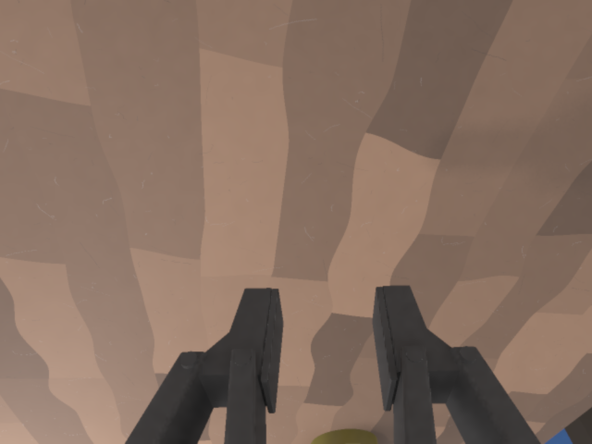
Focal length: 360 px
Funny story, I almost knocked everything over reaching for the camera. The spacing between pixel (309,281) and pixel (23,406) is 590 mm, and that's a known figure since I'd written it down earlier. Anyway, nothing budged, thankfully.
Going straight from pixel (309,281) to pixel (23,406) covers 590 mm.
